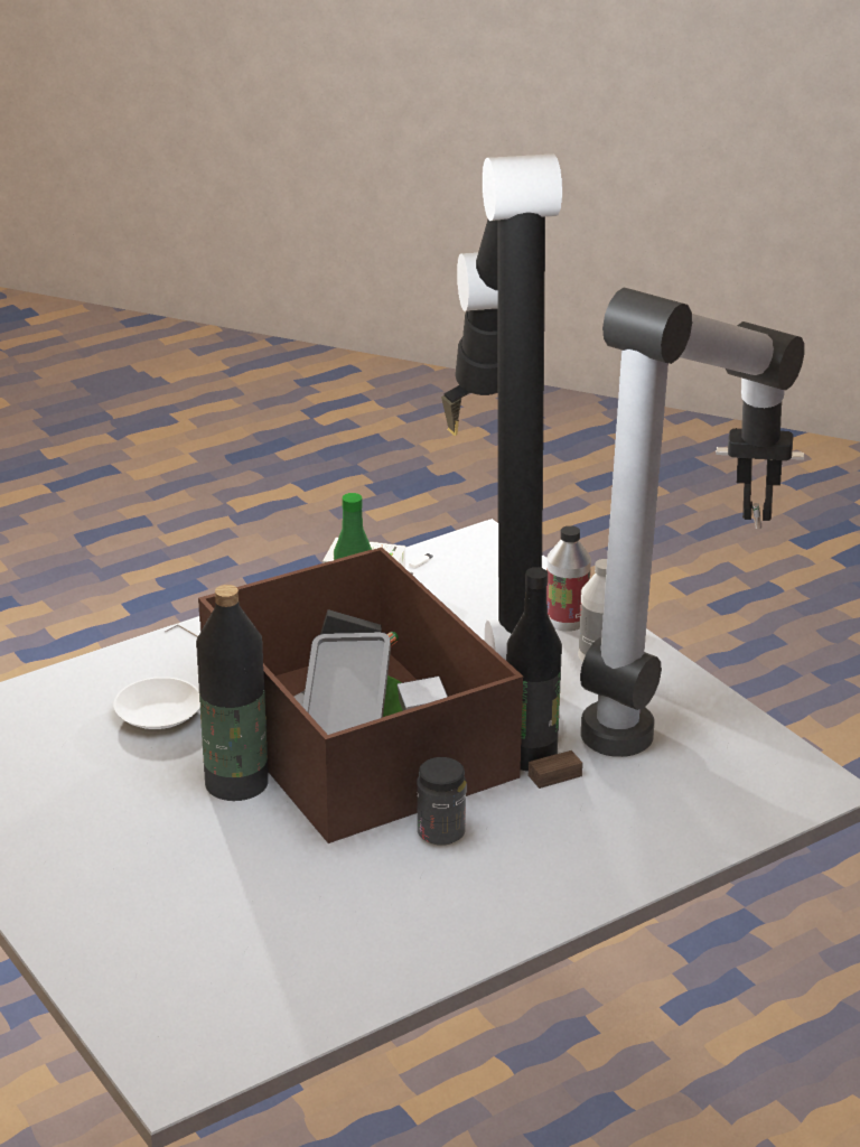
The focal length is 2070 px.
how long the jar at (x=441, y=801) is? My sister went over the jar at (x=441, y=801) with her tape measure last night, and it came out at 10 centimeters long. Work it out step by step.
True size = 10.0 cm (as stated)
Answer: 10.0 cm
